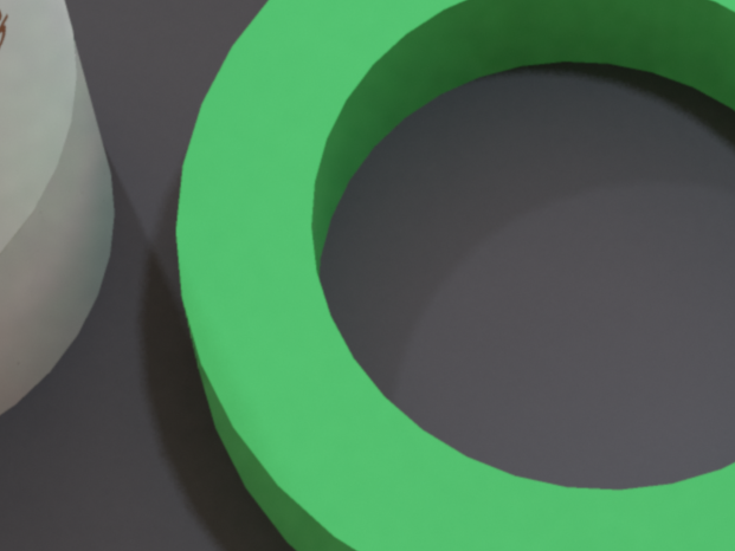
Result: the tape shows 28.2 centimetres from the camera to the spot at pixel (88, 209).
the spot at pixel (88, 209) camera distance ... 28.2 centimetres
